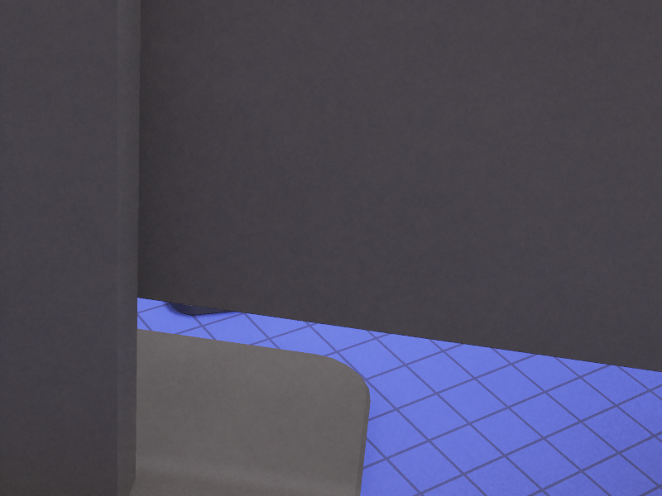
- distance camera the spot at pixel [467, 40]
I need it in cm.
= 31
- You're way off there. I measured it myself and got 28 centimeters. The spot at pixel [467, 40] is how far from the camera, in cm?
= 28
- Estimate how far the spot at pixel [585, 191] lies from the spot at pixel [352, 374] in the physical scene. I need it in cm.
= 15.5
